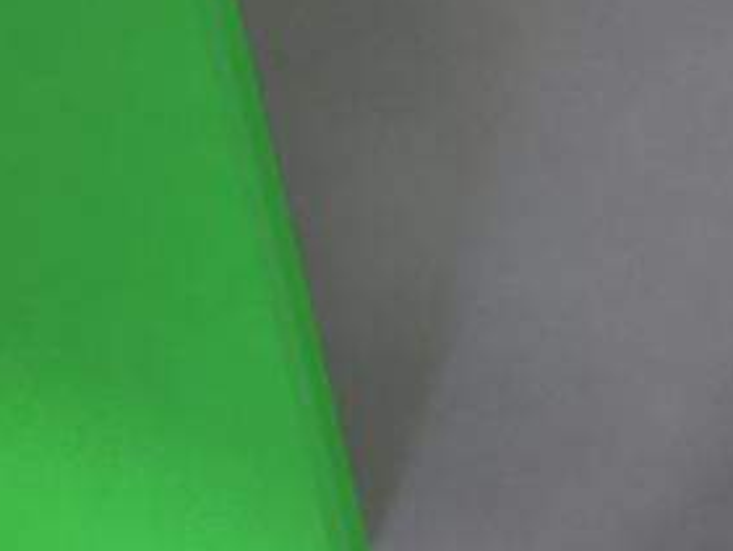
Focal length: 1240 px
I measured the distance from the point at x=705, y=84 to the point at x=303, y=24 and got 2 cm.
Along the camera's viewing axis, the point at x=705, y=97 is 6 cm out.
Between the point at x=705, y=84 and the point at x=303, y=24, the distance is 2 cm.
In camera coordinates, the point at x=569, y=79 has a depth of 6 cm.
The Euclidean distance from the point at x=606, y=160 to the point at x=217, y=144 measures 3 cm.
